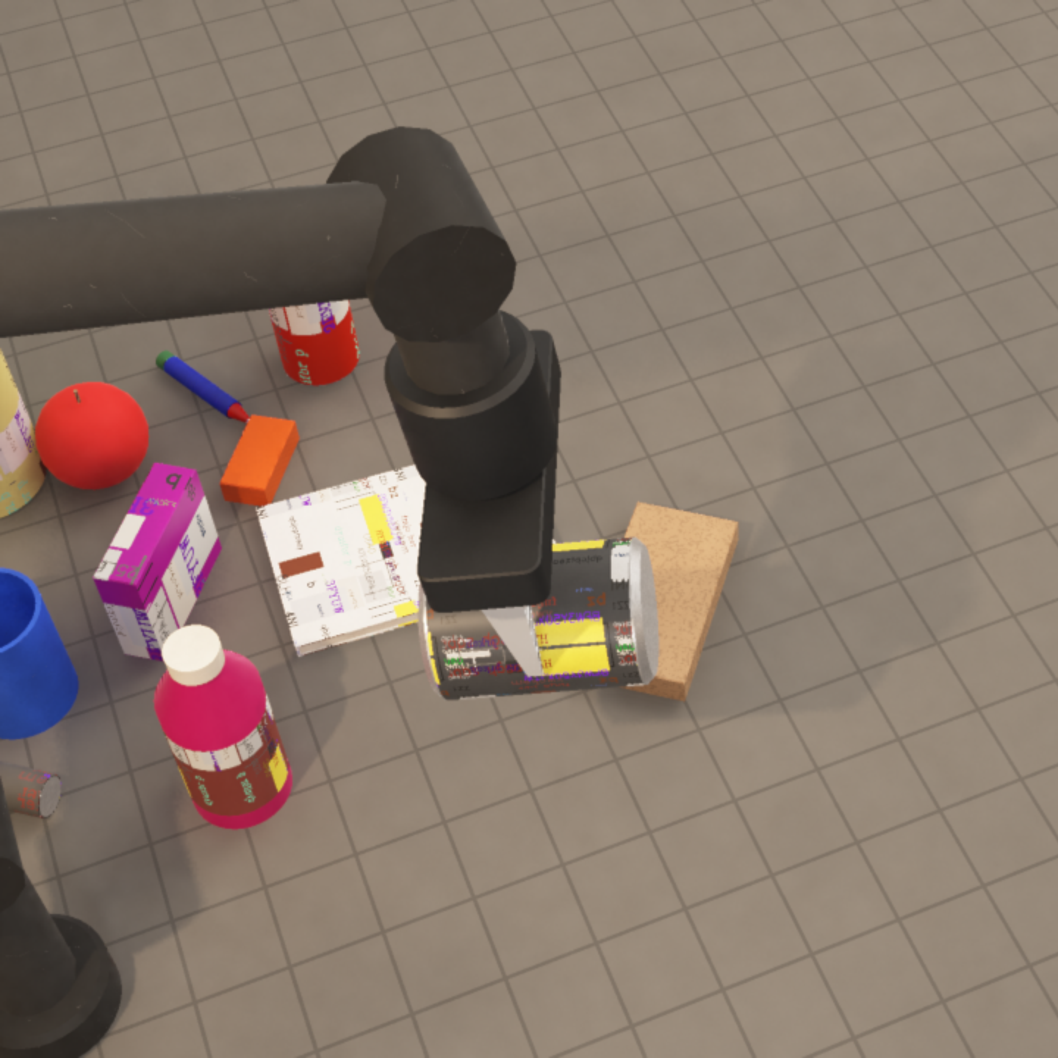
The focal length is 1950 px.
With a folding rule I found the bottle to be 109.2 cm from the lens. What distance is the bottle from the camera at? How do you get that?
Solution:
Depth = 109.2 cm (from the question)
No estimate is needed, so the answer is 109.2 cm.
